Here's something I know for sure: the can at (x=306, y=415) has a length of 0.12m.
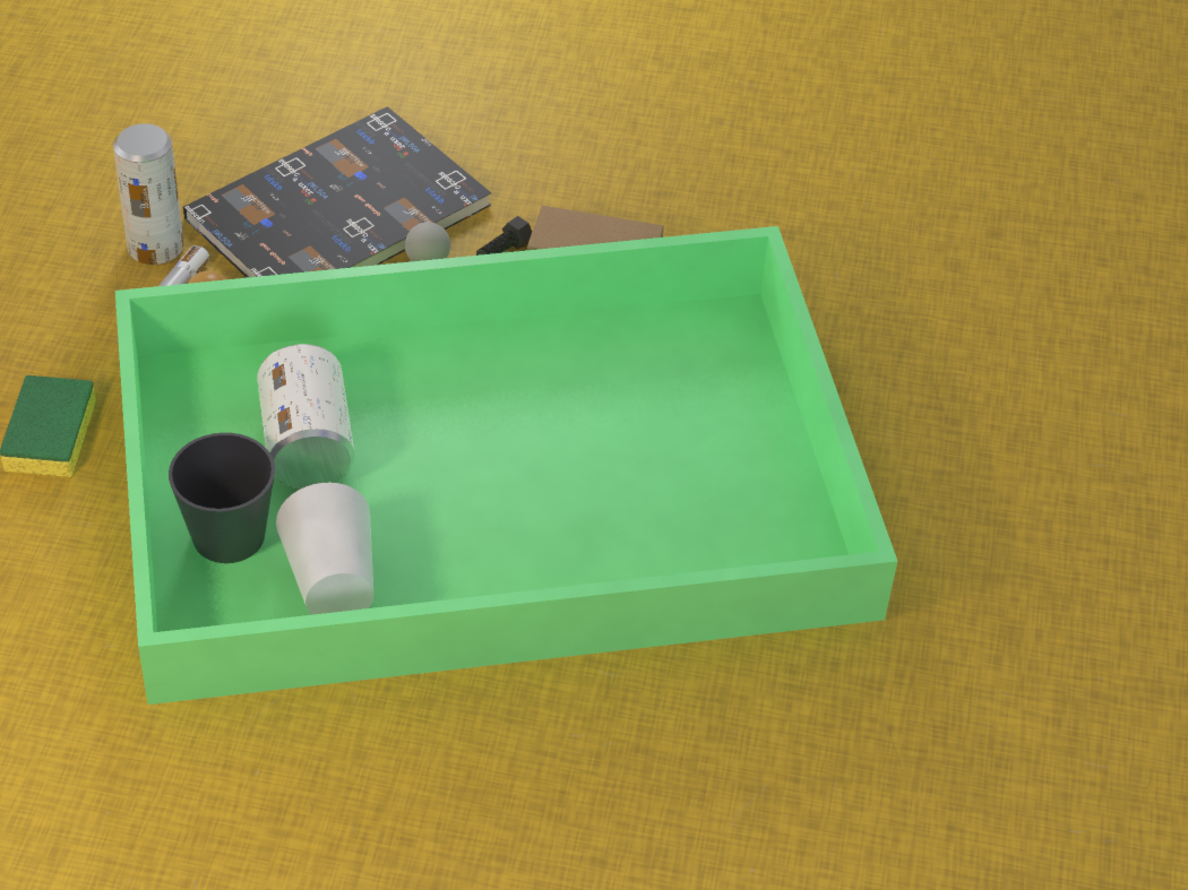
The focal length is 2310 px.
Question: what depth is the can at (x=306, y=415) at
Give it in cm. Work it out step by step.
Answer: Physical size = 12.0 cm, as given
Opposite edges: (293, 345), (315, 483)
Apparent size = sqrt((315 - 293)^2 + (483 - 345)^2) = 140 px
Depth = focal length * physical size / apparent size = 2310 * 12.0 / 140 = 198.0 cm
